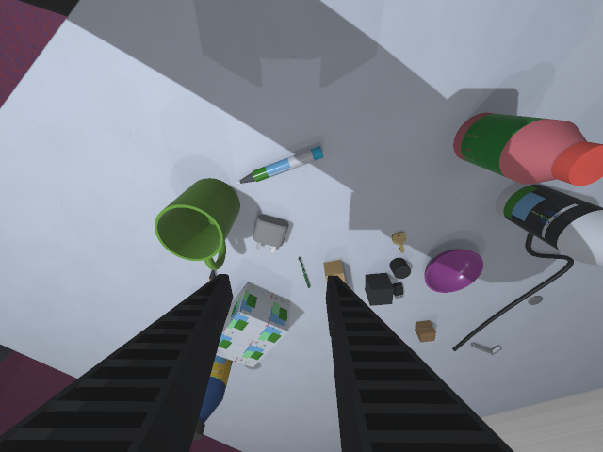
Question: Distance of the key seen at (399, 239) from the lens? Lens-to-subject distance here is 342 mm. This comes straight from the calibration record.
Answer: It's 342 mm, as stated.

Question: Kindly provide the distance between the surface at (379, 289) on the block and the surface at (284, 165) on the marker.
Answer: 235 mm

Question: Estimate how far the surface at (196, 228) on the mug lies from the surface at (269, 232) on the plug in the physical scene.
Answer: 98 mm

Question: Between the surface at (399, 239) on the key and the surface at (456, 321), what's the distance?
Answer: It comes to 250 mm.

